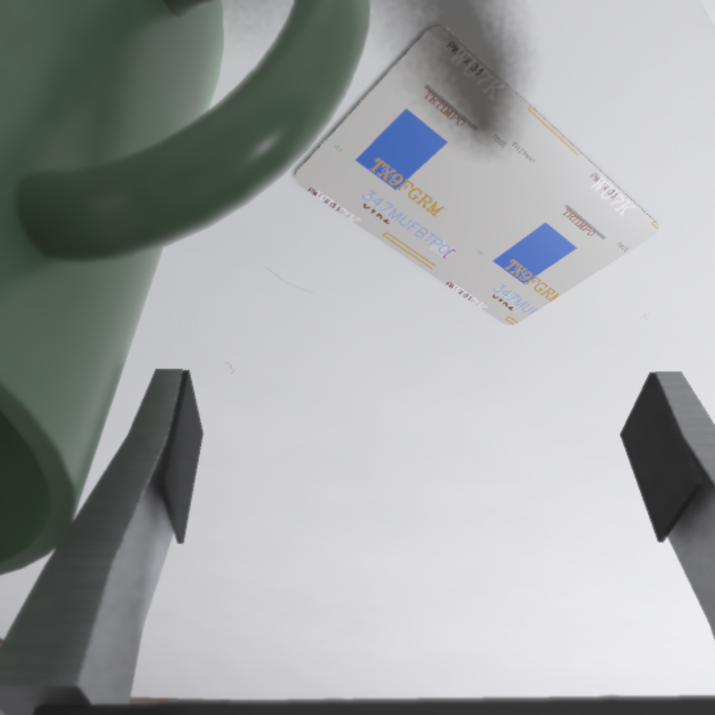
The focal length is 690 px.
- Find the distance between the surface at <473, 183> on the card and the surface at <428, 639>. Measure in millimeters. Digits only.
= 369
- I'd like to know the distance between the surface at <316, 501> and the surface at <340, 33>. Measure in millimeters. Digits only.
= 260
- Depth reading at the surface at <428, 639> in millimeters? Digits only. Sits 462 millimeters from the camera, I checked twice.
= 462
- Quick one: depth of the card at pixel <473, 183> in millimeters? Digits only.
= 177
